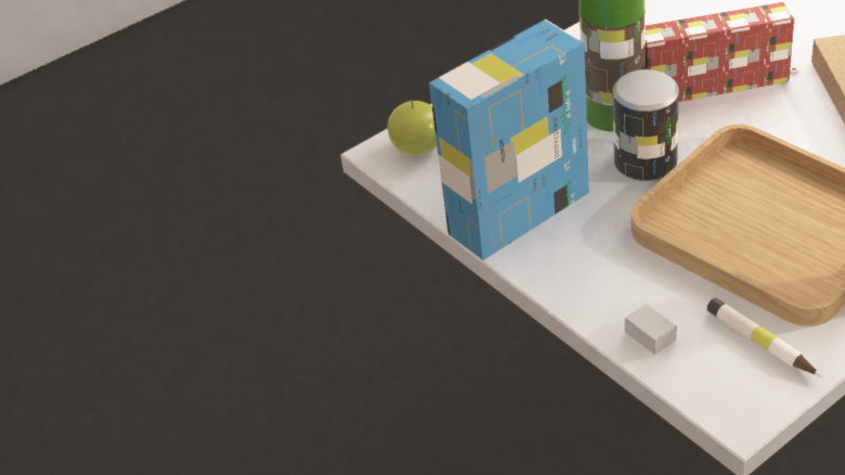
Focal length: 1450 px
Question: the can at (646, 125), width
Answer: Approximately 0.07 m

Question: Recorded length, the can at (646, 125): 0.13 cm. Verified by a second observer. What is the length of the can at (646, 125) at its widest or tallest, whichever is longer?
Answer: That 0.13 cm doesn't fit this picture. I'd estimate 0.13 m.

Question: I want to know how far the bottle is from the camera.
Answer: Approximately 1.62 m

